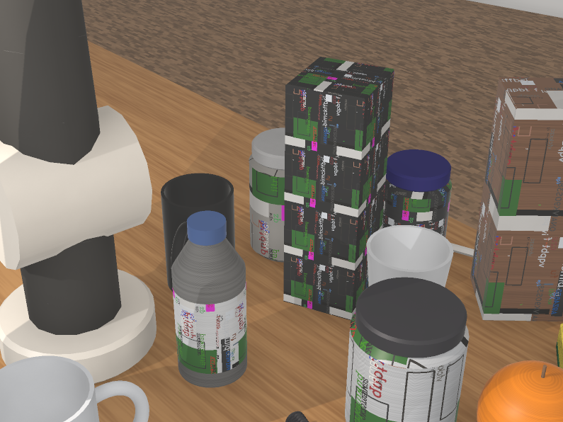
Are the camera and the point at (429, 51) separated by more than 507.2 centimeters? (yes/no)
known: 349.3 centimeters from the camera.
No.
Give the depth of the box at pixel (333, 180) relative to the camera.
71.6 centimeters.
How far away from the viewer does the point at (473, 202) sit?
242.9 centimeters.
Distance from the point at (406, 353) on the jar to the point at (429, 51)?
304.8 centimeters.
